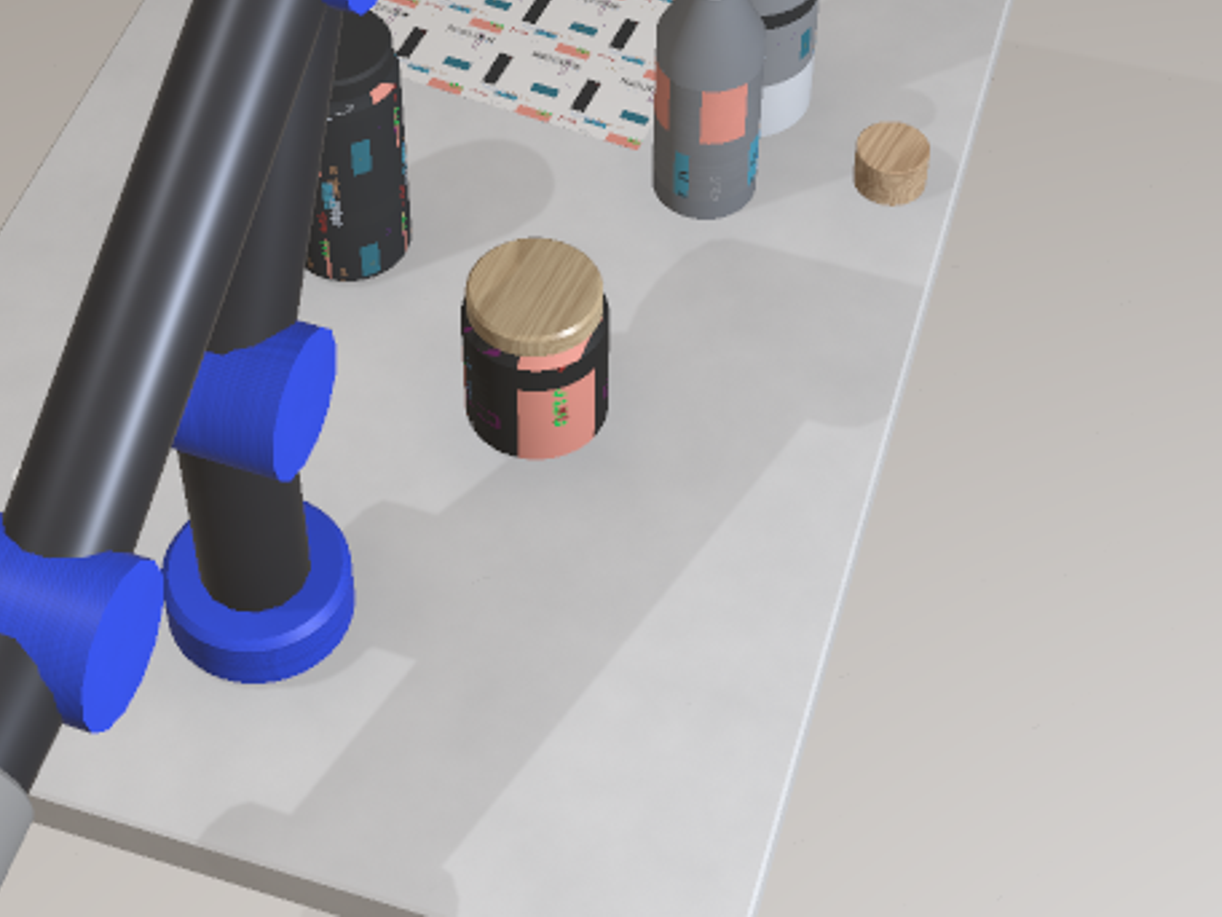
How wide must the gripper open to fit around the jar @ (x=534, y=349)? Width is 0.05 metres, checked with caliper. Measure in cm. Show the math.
True size ≈ 5.0 cm (given)
Answer: 5.0 cm
